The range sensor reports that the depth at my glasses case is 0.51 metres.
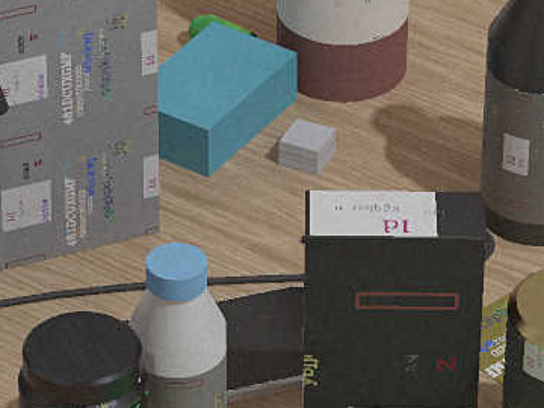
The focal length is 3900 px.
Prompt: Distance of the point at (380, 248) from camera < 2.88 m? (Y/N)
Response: Y

